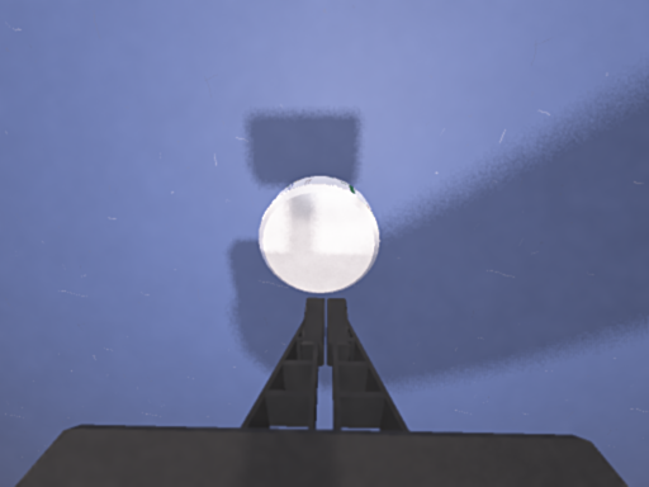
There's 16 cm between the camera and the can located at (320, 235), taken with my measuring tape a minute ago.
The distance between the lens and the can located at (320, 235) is 16 cm.
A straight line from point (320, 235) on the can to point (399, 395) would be 23.7 cm long.
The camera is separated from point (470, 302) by 22.1 cm.
